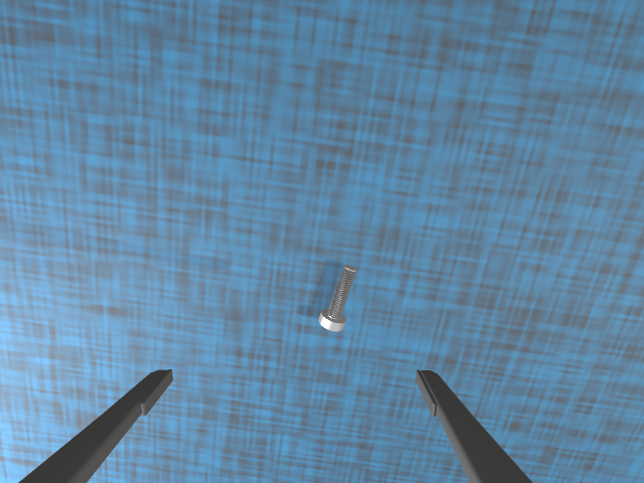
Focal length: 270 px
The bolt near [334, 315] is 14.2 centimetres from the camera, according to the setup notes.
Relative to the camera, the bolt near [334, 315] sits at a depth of 14.2 centimetres.
